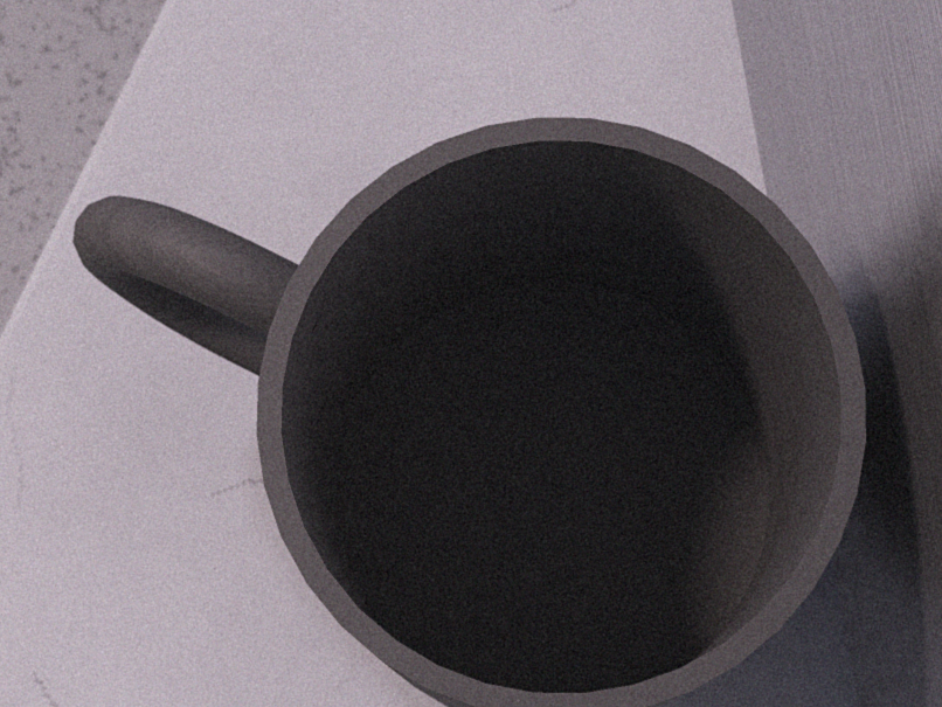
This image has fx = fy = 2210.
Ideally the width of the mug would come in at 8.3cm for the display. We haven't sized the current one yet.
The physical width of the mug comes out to 7.2cm.
